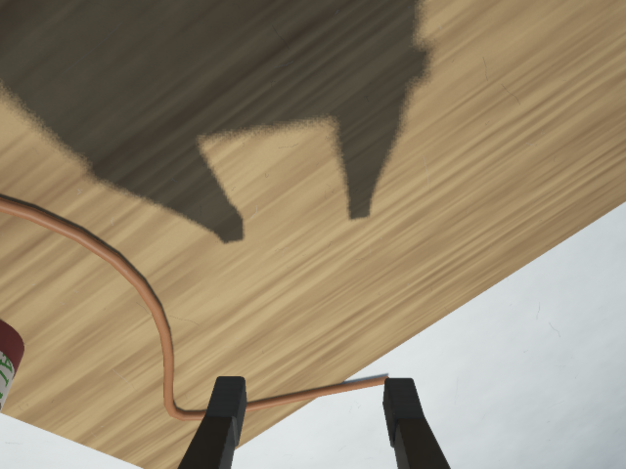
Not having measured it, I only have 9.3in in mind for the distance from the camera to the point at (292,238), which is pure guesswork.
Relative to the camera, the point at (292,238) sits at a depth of 8.1in.
